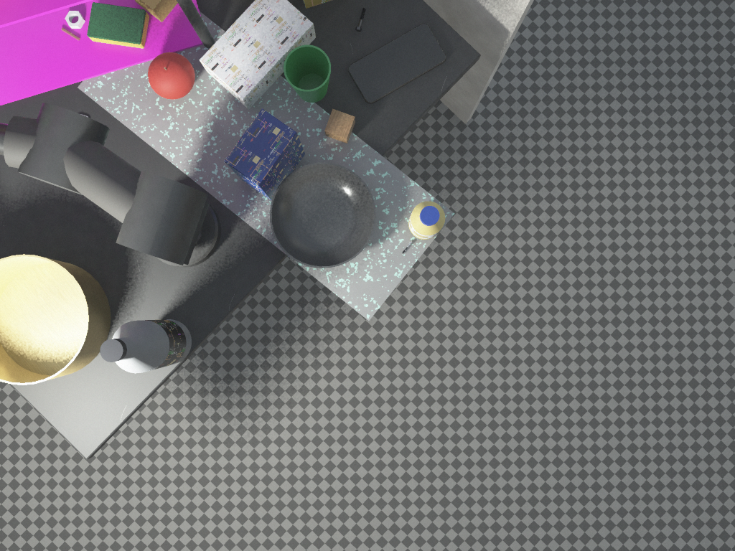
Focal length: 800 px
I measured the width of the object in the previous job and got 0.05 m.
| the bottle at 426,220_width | 0.05 m |
